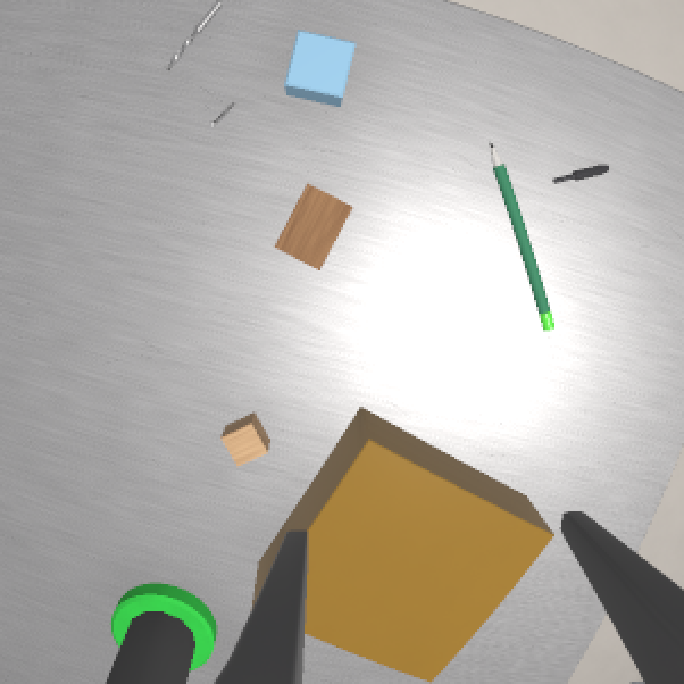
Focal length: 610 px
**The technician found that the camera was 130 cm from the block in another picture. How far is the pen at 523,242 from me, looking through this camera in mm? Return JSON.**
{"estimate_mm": 409}

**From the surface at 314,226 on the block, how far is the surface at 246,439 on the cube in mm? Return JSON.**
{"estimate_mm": 155}

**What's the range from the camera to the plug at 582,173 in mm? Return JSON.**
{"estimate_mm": 402}

